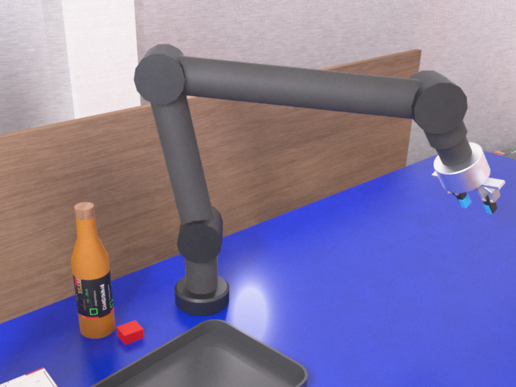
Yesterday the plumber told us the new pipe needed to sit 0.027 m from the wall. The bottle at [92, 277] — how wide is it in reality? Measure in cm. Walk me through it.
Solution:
Distance ≈ 97.3 cm
Opposite edges: (72, 272), (109, 268)
Size in pixels = √((109 − 72)² + (272 − 268)²) = 37 px
Focal length ≈ 600 px
Actual size = distance × size in pixels / focal length = 97.3 × 37 / 600 = 6.0 cm
